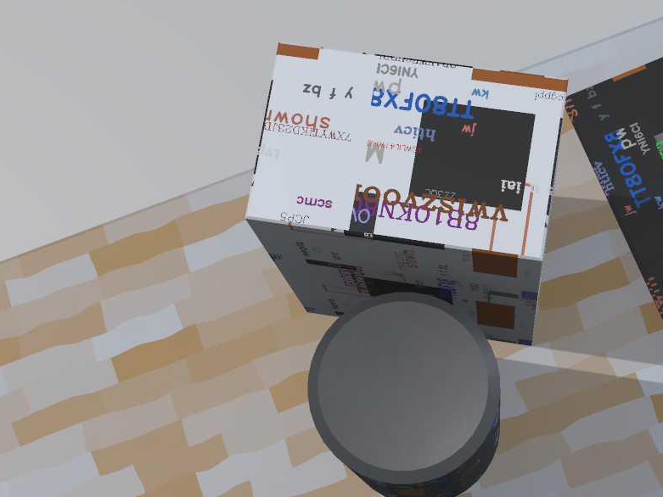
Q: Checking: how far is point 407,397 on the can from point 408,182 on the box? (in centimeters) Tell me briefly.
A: Roughly 7.7 cm in a straight line.
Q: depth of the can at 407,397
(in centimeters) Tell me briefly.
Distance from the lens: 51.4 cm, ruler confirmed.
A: The camera is 51.4 cm from the can at 407,397.
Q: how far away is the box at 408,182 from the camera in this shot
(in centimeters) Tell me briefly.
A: It's 48.6 cm away.
